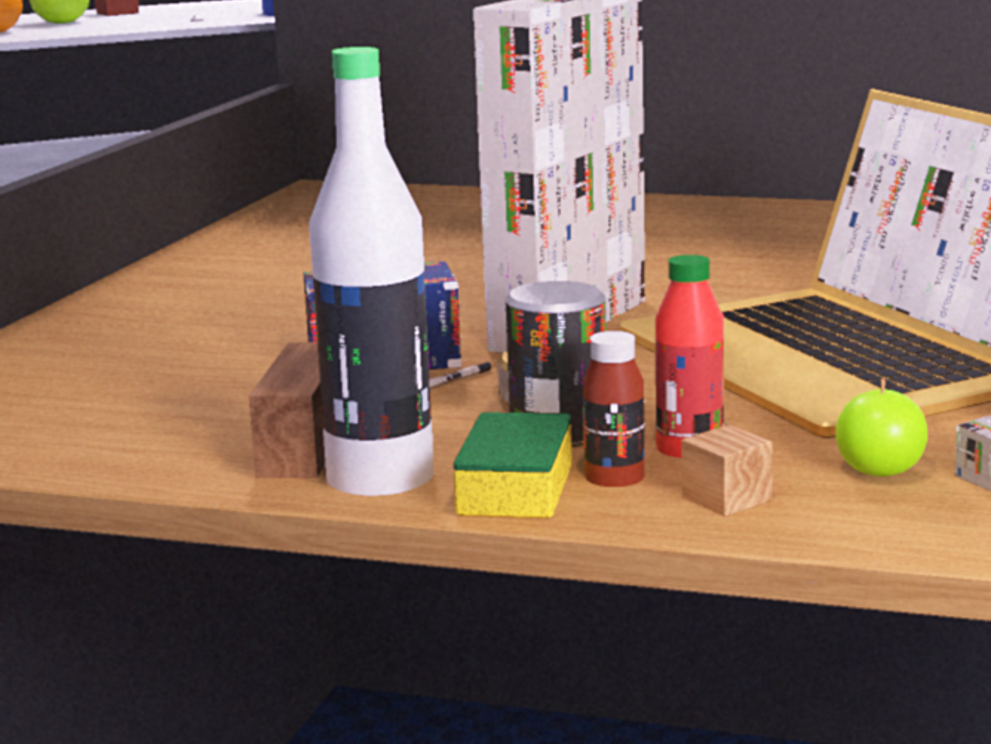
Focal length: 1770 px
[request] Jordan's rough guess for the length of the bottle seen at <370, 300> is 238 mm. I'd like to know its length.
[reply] ~305 mm
